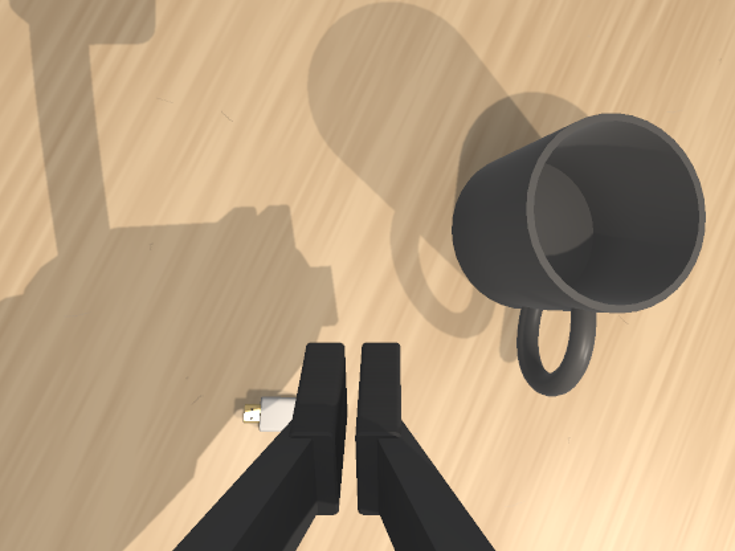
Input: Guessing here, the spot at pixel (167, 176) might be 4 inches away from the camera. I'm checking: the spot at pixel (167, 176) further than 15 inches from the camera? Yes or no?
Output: No
